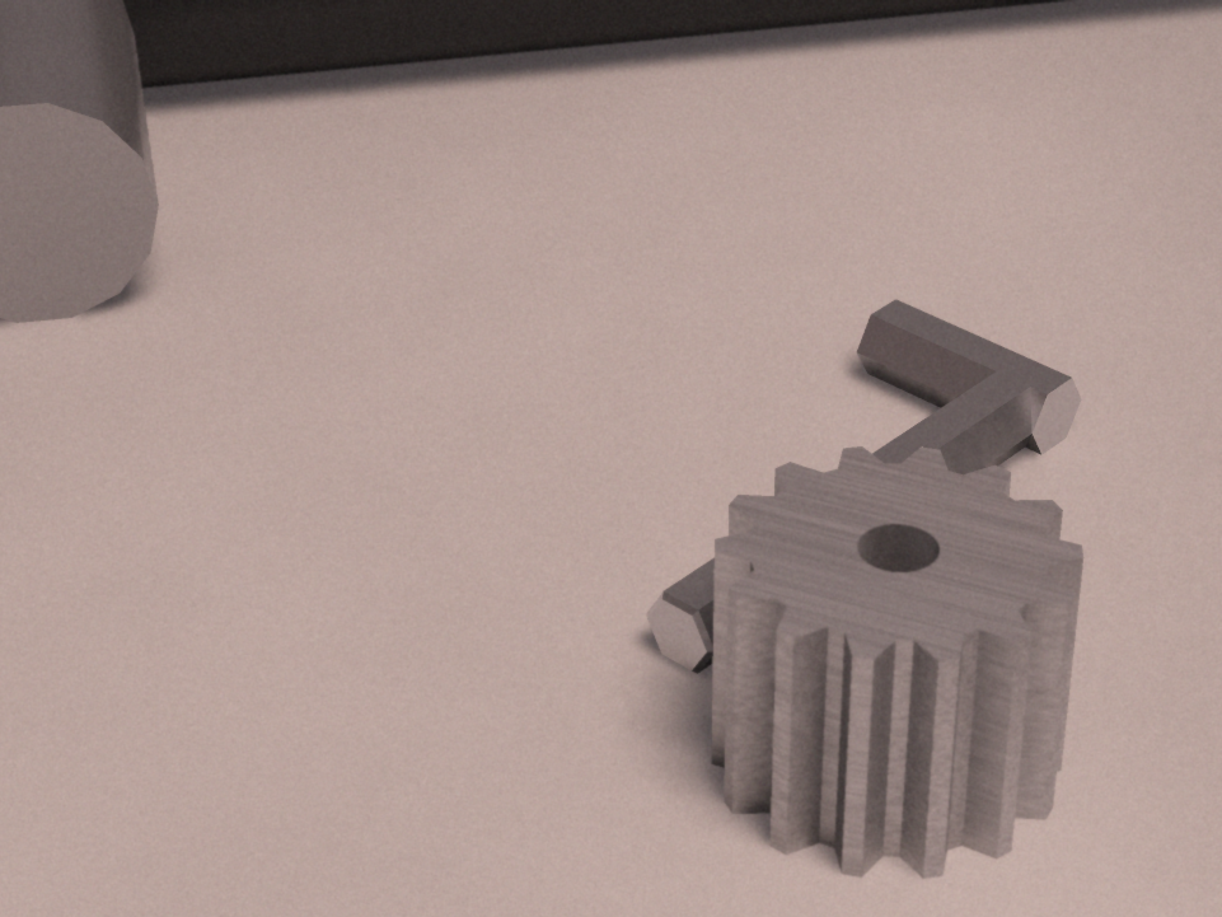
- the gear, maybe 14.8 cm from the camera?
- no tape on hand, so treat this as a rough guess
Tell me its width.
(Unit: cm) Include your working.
Distance ≈ 24.3 cm
Edge pixels: (713, 659), (1071, 666)
Size in the image = √((1071 - 713)² + (666 - 659)²) = 358 px
Focal length ≈ 2870 px
Physical size = distance · size in the image / focal length = 24.3 · 358 / 2870 = 3.0 cm
